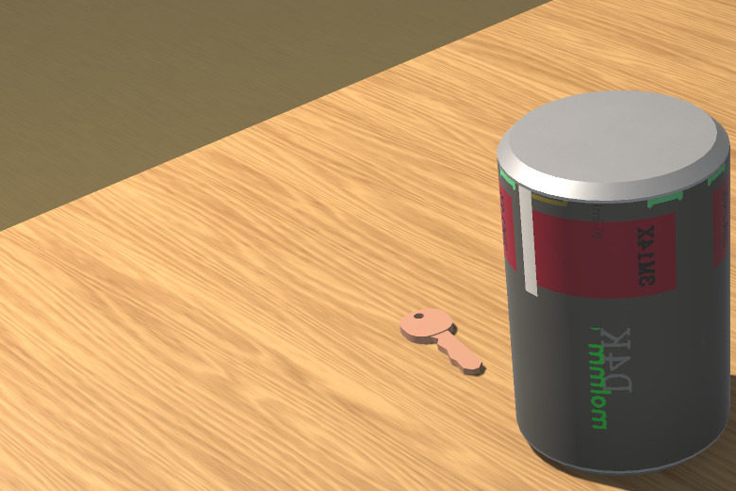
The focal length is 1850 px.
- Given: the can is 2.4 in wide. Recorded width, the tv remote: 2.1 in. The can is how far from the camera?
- 19.1 in
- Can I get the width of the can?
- 2.4 in
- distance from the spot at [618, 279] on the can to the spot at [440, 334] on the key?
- 4.6 in
